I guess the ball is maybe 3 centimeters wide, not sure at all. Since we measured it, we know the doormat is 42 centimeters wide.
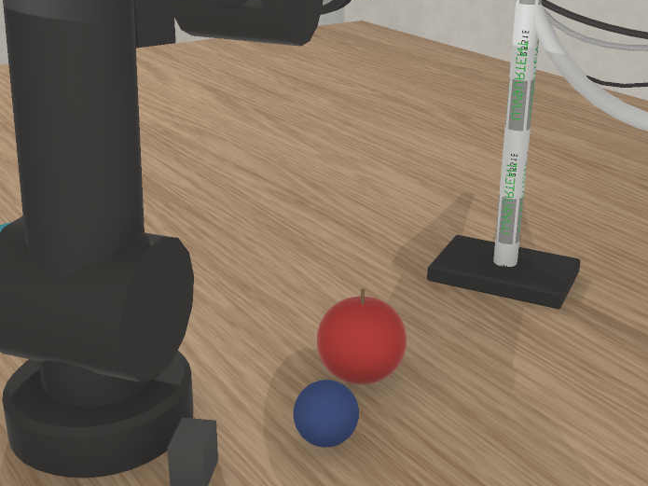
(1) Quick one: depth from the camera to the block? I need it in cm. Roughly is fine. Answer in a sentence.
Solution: In camera coordinates, the block has a depth of 50 centimeters.
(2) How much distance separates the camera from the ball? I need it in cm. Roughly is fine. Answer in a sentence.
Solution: The depth at the ball is 52 centimeters.
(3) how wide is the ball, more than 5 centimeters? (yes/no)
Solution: no
